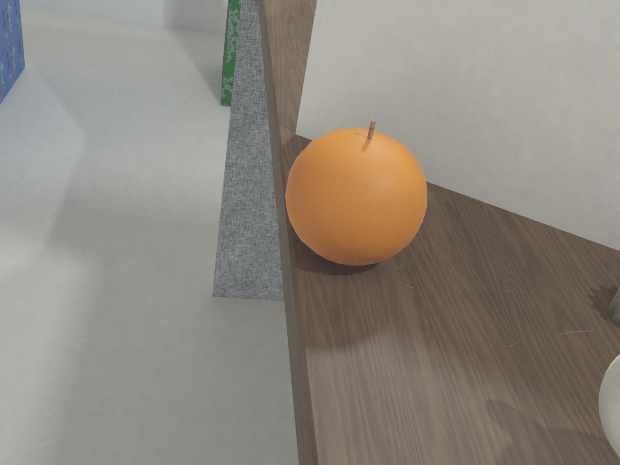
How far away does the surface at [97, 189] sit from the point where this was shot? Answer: 165.3cm.
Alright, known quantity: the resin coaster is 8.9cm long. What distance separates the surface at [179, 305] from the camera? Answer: That's 136.3cm.
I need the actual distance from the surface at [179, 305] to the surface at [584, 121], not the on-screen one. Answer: Roughly 108.3cm.
